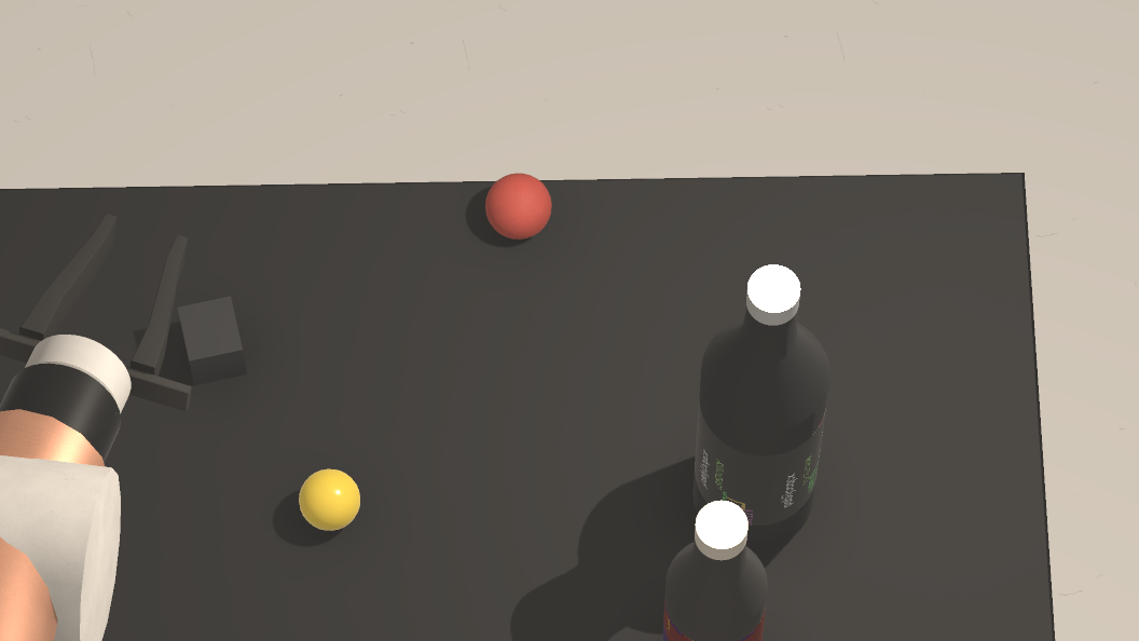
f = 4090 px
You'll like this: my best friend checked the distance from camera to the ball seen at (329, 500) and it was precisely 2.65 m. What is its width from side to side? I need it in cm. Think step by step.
Depth = 265.0 cm, as given
Edge pixels: (299, 500), (359, 500)
Apparent span = 359 − 299 = 60 px
True span = depth × apparent span ÷ focal length = 265.0 × 60 ÷ 4090 = 3.9 cm
